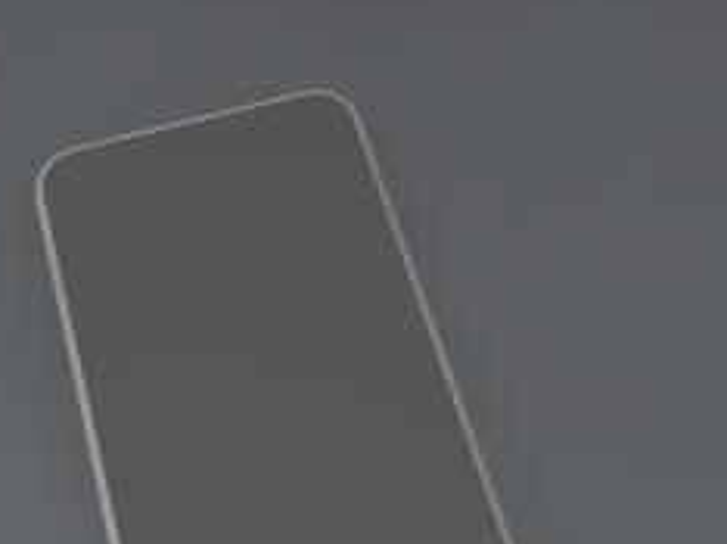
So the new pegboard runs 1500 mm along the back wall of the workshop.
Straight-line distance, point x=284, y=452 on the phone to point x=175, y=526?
~25 mm
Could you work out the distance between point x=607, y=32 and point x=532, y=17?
~18 mm
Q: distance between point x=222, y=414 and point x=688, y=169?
~122 mm
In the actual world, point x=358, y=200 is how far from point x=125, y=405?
~67 mm
